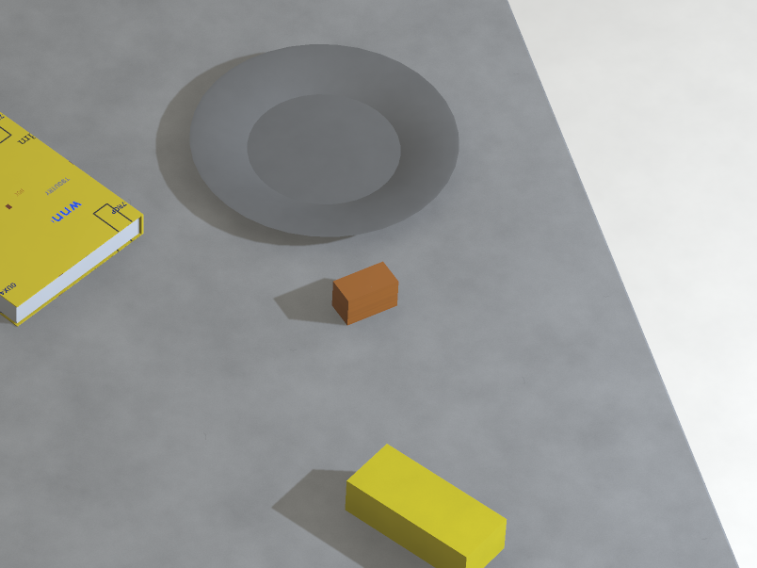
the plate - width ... 0.21 m.
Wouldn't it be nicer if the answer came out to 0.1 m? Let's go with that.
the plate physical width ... 0.21 m.
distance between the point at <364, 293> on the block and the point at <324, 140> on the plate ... 0.18 m.
